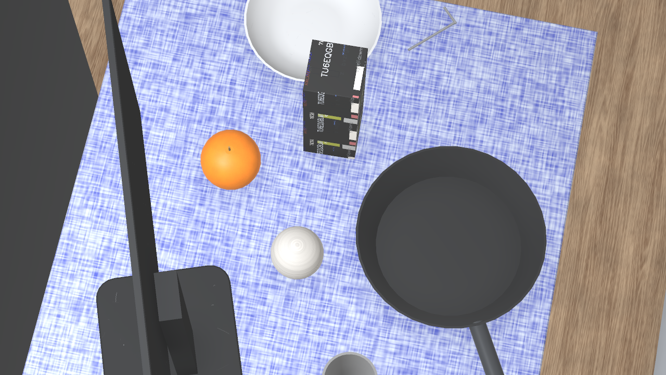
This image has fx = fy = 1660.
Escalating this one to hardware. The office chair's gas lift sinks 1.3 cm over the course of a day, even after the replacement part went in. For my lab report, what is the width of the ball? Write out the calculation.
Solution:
Depth ≈ 206.4 cm
Edge pixels: (278, 271), (315, 234)
Size in pixels = sqrt((315 - 278)^2 + (271 - 234)^2) = 52 px
True size = depth * size in pixels / focal length = 206.4 * 52 / 1660 = 6.5 cm
